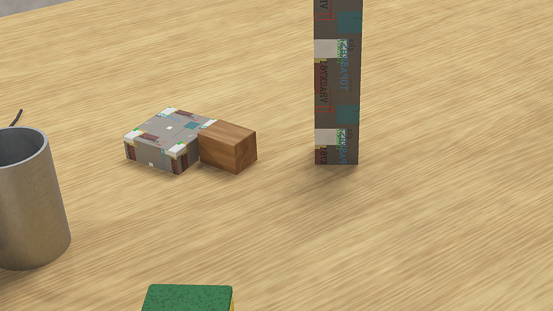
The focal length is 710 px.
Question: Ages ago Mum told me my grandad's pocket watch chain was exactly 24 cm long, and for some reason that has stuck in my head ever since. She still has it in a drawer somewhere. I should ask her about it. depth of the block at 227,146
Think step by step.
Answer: Actual size: about 6.8 cm
Edge pixels: (197, 137), (256, 156)
Apparent size = sqrt((256 - 197)^2 + (156 - 137)^2) = 62 px
Distance from the camera = focal length * actual size / apparent size = 710 * 6.8 / 62 = 77.9 cm
